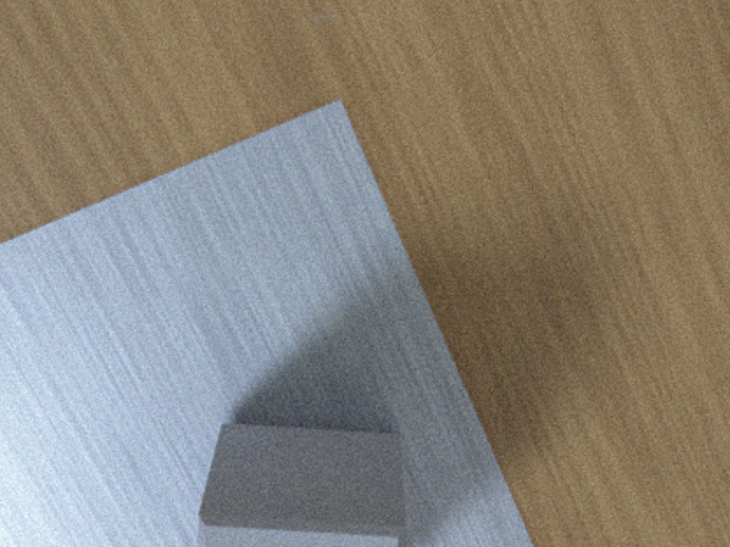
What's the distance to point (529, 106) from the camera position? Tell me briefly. Point (529, 106) has a depth from the camera of 19.2 centimeters.
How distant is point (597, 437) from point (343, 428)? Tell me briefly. The 3D distance between point (343, 428) and point (597, 437) comes to 5.2 centimeters.
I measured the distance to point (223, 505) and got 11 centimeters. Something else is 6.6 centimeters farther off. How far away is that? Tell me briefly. That comes to 17.6 centimeters.
